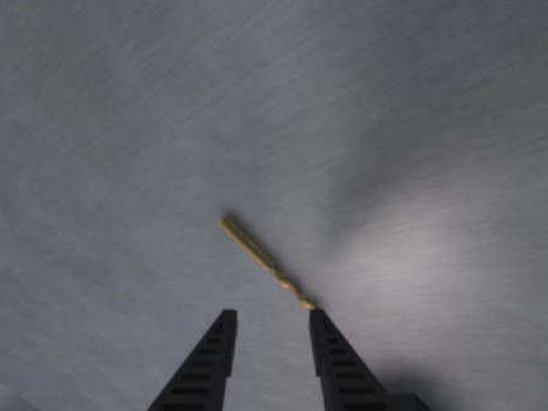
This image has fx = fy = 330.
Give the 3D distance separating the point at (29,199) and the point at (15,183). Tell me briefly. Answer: roughly 0.013 m
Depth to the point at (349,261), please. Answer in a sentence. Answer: The camera is 0.154 m from the point at (349,261).
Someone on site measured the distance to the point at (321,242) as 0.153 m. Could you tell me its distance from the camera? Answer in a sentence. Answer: That's 0.153 m.
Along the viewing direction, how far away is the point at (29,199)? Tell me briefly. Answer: 0.222 m from the camera.
